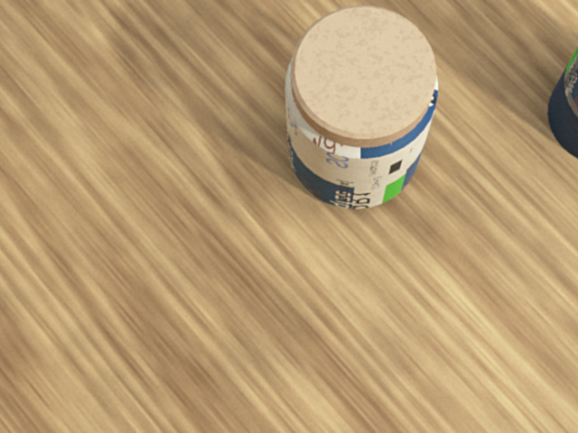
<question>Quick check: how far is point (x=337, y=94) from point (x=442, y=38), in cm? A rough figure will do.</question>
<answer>~15 cm</answer>
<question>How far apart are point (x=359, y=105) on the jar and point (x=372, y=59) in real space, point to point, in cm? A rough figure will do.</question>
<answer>It's about 2 cm.</answer>
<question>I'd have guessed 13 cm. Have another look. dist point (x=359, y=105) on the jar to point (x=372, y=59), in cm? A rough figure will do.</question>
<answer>Close to 2 cm.</answer>
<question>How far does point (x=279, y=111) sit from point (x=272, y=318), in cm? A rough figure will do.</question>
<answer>roughly 12 cm</answer>
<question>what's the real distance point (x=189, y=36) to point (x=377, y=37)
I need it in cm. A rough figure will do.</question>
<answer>I get 16 cm.</answer>
